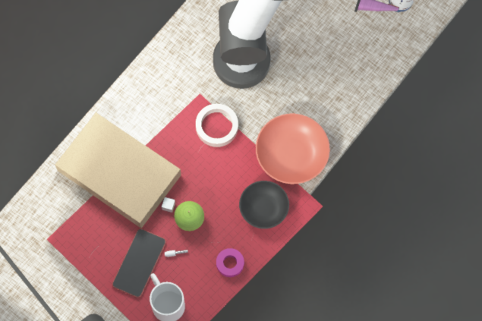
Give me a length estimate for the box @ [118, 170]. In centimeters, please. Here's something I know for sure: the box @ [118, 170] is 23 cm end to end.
23 cm
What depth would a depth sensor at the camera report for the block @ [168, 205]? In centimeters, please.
247 cm
